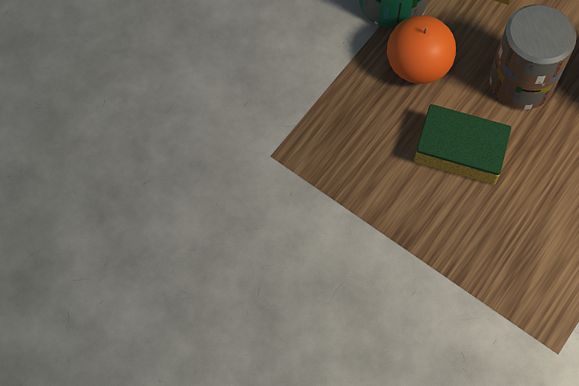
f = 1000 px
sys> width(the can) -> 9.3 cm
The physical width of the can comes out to 9.3 cm.
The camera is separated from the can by 134.7 cm.
